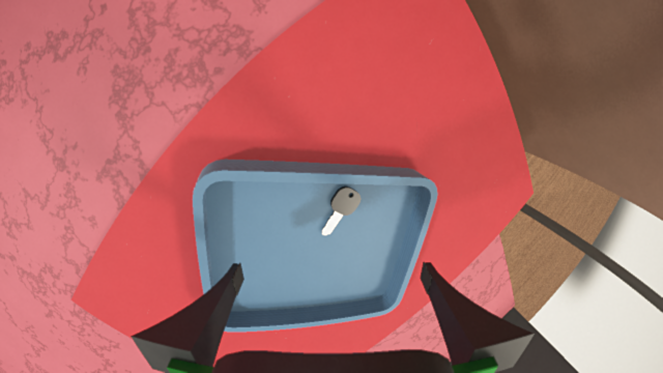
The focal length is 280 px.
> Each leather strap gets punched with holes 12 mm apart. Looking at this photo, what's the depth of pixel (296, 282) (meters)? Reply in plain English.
It's 0.212 m away.
